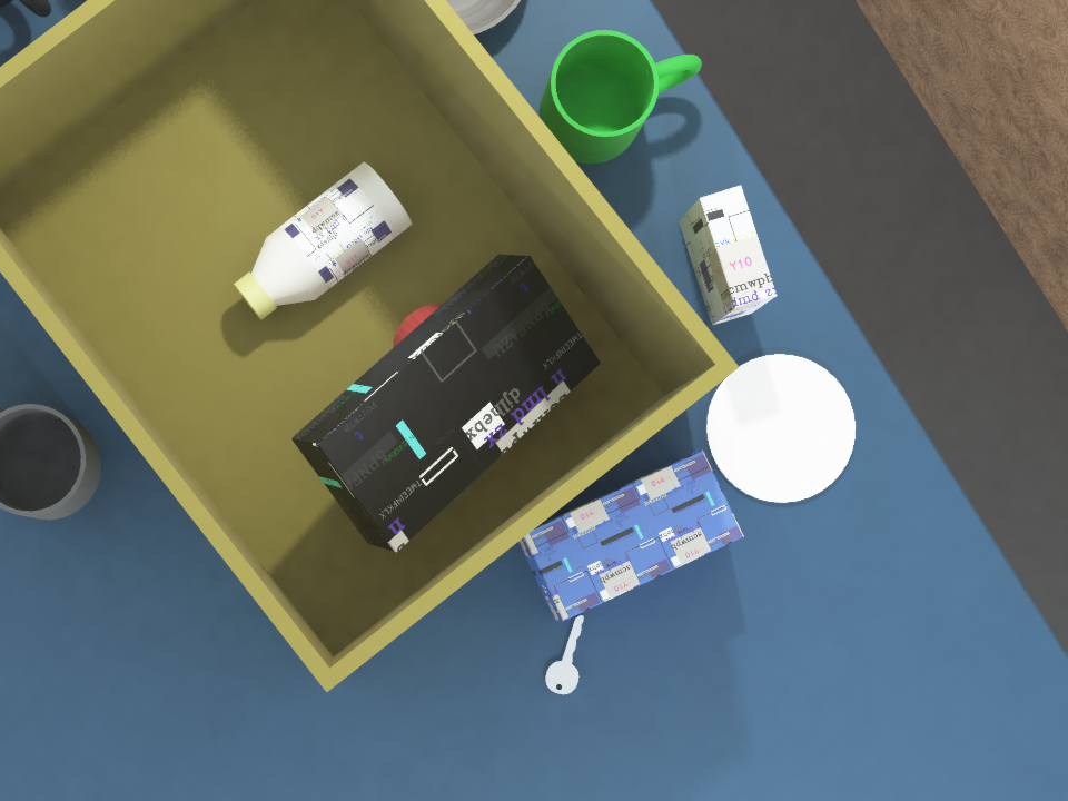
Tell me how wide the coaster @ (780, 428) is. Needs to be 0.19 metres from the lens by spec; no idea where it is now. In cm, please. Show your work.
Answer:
Distance from the camera ≈ 152.7 cm
Endpoints: (715, 461), (846, 395)
Apparent span = sqrt((846 - 715)^2 + (461 - 395)^2) = 147 px
Focal length ≈ 2290 px
True span = distance from the camera * apparent span / focal length = 152.7 * 147 / 2290 = 9.8 cm
